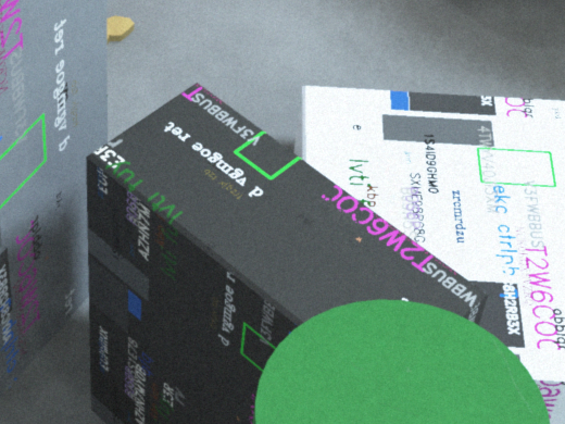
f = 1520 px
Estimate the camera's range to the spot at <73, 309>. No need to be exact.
14 inches
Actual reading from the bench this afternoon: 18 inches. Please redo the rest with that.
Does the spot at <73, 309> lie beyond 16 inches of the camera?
yes
